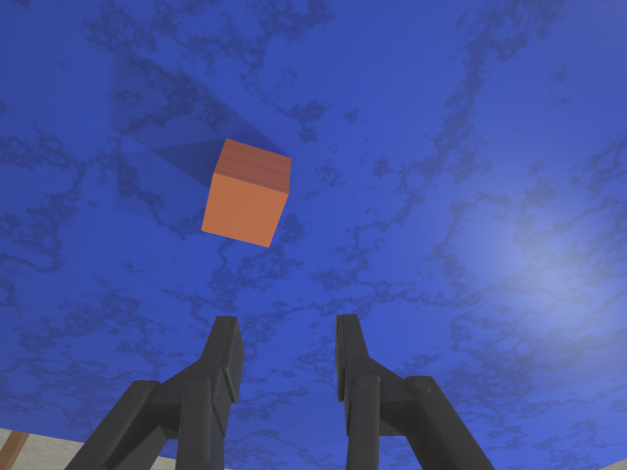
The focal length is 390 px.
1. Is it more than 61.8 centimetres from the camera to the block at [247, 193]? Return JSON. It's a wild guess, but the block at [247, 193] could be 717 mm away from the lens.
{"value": false}
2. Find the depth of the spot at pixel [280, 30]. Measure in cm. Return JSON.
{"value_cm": 21.5}
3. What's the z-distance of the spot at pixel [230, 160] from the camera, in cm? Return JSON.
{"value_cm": 23.6}
